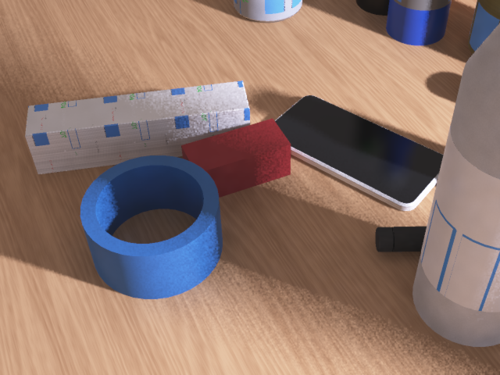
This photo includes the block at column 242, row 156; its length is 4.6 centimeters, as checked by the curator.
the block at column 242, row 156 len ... 4.6 centimeters.
